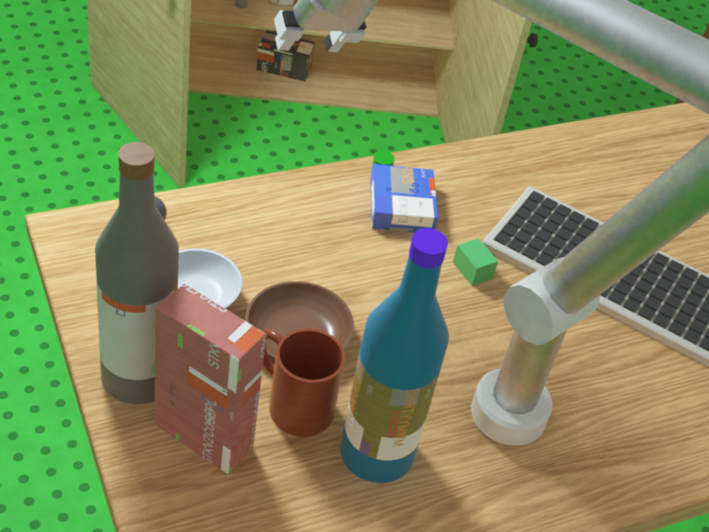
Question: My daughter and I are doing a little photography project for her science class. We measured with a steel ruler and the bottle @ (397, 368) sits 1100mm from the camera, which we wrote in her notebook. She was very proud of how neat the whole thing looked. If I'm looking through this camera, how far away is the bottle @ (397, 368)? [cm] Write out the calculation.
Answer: Distance = 110.0 cm, as given
So the depth is 110.0 cm.
